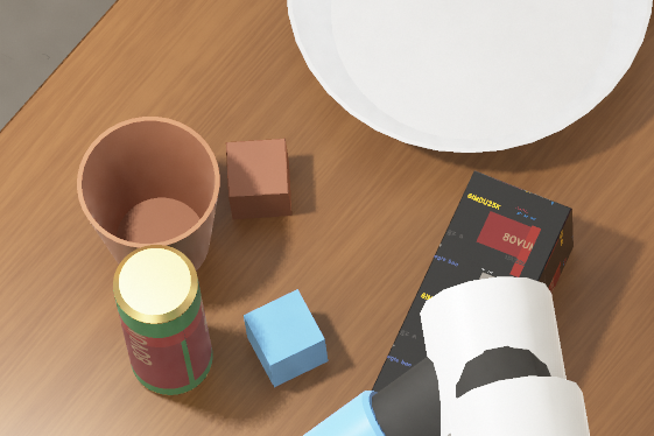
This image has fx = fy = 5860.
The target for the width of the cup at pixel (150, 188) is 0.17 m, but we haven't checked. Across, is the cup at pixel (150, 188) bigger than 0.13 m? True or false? false
